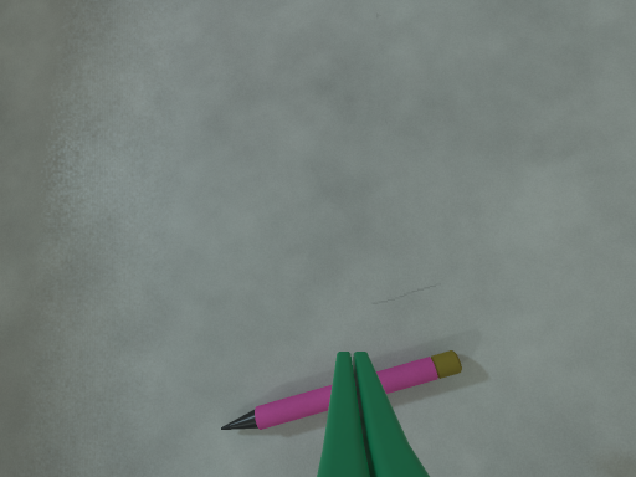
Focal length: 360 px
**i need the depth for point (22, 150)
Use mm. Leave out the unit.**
217

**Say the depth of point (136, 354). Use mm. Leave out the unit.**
189

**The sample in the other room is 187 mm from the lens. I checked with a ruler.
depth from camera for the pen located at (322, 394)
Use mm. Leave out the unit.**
167

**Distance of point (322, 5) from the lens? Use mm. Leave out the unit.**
212

